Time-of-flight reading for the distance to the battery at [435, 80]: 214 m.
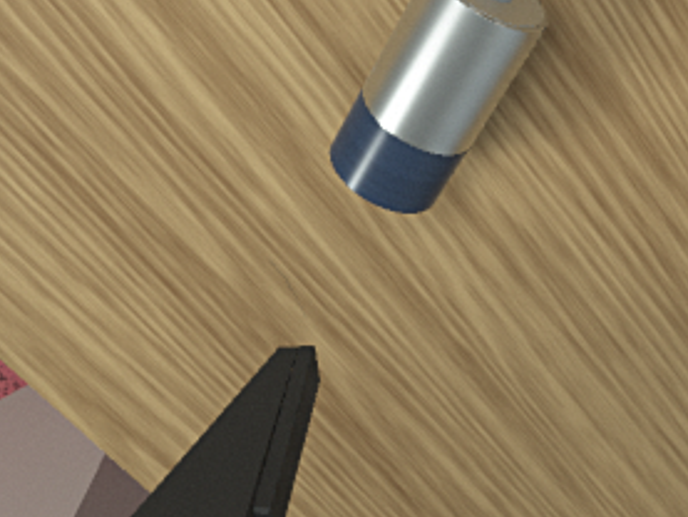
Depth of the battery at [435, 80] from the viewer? I think there's been a mix-up: it looks like 214 mm, not 214 m.
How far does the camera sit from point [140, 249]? Around 288 mm
